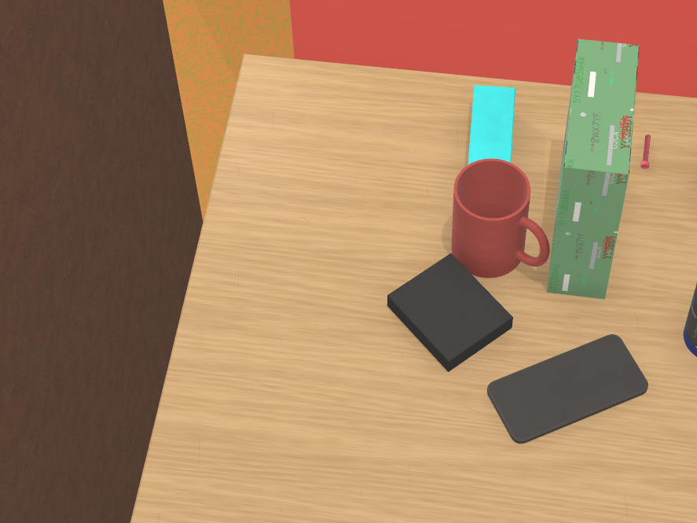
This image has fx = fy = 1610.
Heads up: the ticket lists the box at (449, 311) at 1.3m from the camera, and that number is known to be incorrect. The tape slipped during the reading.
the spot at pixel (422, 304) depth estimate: 1.7m
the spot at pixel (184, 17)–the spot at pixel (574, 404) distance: 1.5m
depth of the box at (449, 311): 1.7m
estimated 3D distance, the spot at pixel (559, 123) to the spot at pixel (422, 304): 0.3m
